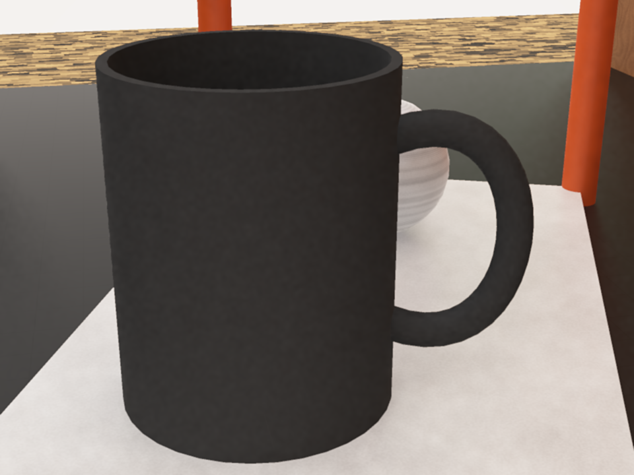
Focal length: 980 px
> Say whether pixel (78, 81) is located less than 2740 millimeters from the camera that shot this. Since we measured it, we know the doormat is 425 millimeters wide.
no
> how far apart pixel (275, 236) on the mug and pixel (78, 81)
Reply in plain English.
Just about 3774 millimeters.
